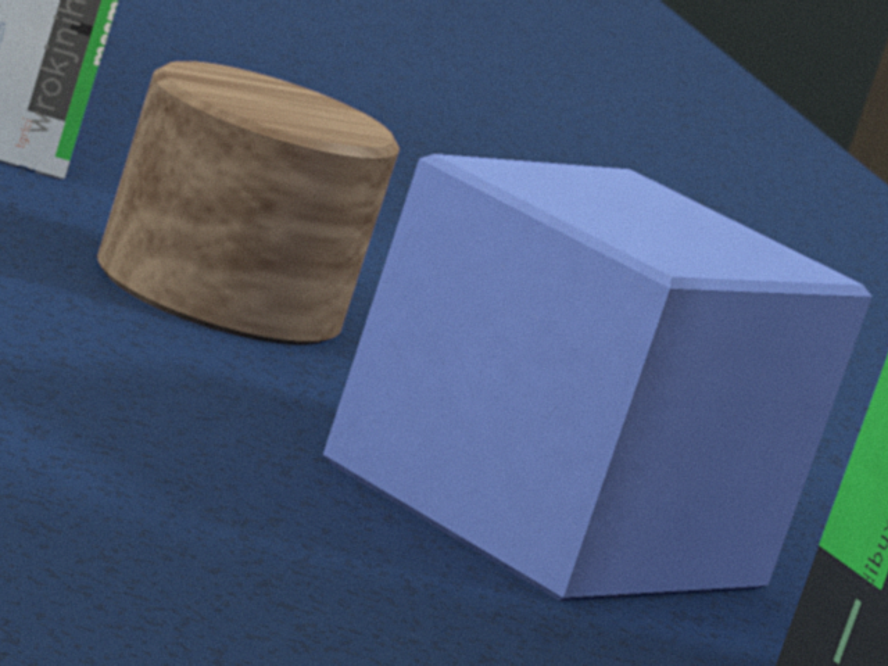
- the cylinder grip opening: 0.04 metres
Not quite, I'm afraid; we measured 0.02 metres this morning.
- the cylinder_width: 0.02 metres
